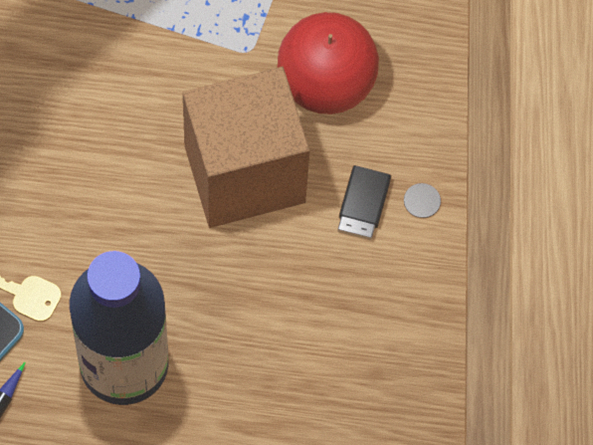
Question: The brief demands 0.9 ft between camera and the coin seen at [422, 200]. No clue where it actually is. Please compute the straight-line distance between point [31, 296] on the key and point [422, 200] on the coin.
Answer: around 0.9 ft

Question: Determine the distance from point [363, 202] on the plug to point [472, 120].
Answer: around 0.3 ft

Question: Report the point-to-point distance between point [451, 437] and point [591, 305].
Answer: around 0.9 ft

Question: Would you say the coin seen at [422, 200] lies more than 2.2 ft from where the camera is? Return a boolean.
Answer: true

